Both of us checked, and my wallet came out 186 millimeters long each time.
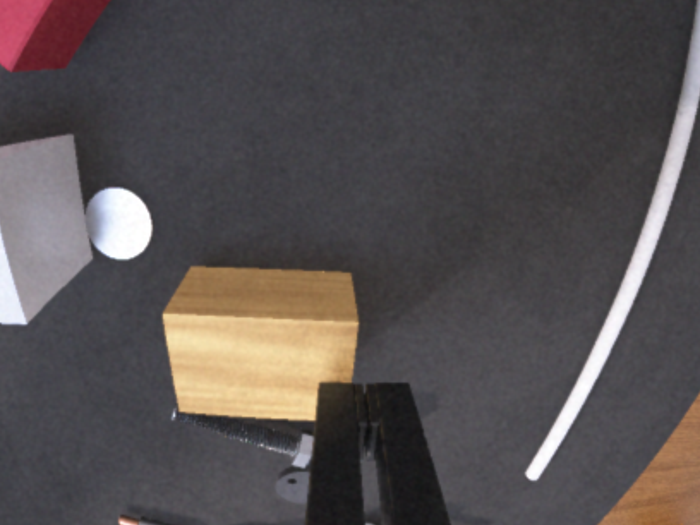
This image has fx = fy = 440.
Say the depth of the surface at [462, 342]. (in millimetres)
140 millimeters

